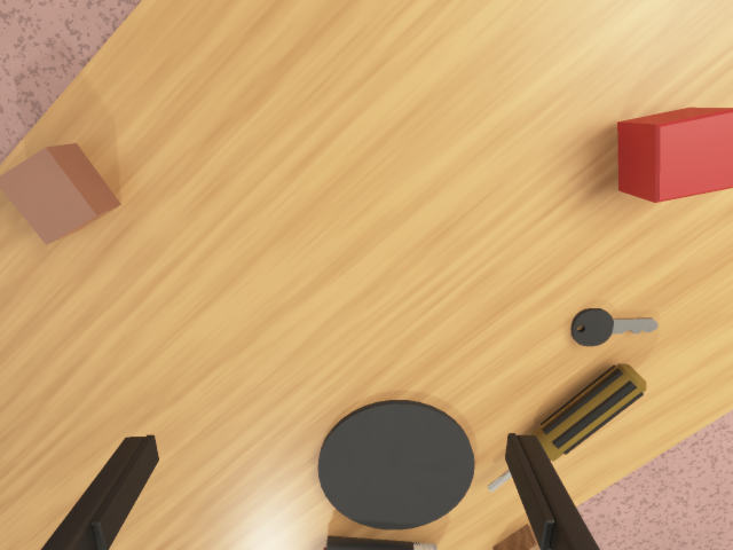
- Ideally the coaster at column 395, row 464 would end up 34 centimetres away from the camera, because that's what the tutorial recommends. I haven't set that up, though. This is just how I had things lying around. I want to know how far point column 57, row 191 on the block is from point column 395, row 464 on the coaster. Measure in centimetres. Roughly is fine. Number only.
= 21
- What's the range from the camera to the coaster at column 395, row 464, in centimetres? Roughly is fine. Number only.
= 26
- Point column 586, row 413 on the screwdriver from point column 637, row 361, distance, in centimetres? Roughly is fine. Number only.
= 4
